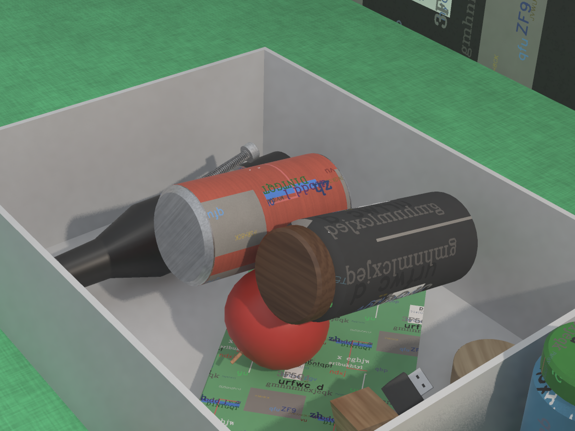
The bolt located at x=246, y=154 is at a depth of 0.802 m.
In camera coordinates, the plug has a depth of 0.586 m.
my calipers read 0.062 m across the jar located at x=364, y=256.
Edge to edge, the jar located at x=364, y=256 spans 0.062 m.
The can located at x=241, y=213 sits 0.626 m from the camera.
